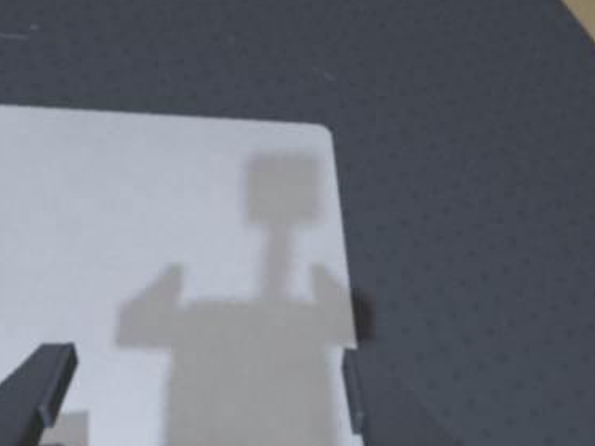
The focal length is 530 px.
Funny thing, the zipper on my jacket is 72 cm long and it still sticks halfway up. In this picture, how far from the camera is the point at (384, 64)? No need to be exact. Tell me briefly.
About 38 cm from the camera.

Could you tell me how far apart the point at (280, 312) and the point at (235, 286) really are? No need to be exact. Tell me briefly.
Straight line: 3 cm.

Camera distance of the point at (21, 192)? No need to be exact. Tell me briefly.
Somewhere near 27 cm.

